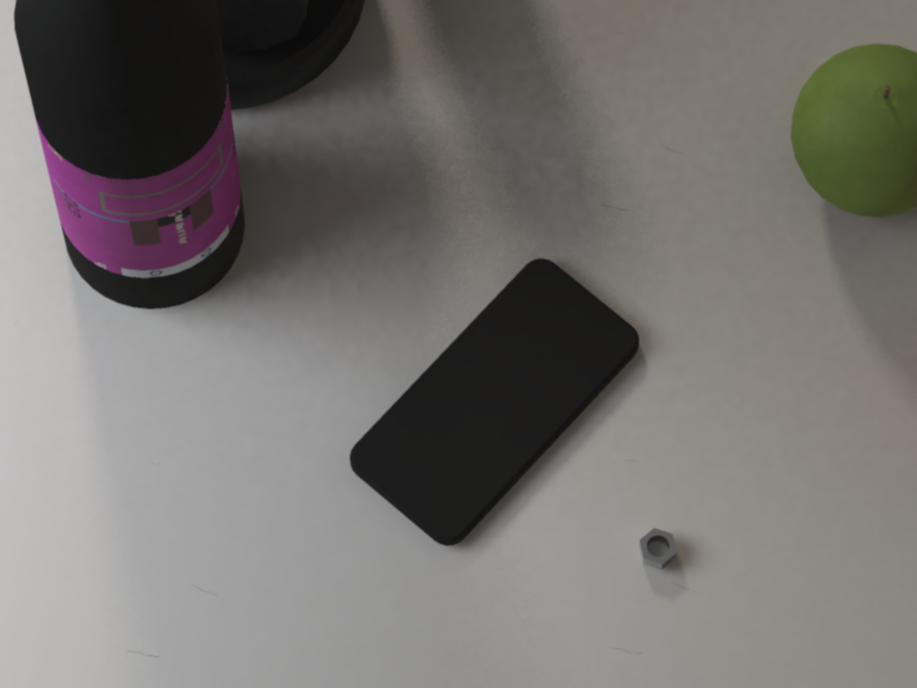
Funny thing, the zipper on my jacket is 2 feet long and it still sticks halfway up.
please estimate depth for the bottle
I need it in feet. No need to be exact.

approx. 6 feet

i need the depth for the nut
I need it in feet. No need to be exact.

approx. 6 feet

